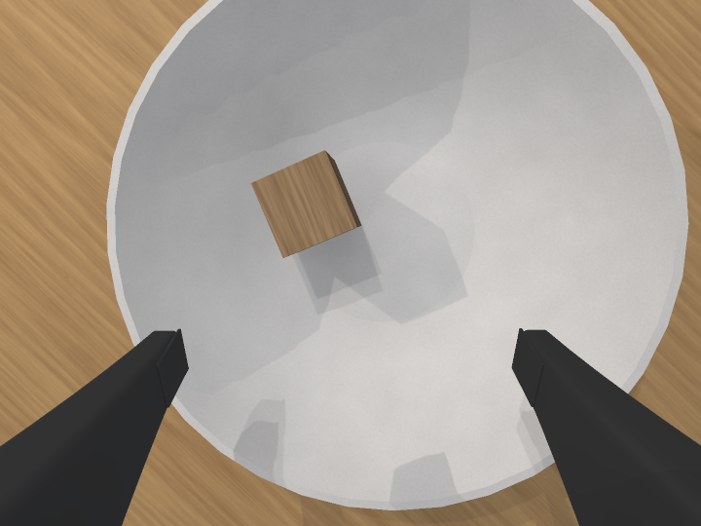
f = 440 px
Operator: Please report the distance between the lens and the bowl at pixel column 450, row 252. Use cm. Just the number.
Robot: 18.9
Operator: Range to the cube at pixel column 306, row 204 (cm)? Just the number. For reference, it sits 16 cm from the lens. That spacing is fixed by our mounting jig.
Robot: 16
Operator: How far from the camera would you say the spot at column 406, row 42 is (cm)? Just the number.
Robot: 16.4
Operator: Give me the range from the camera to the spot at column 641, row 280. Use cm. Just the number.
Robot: 14.6
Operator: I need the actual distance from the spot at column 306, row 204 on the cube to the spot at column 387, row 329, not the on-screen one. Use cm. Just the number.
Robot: 7
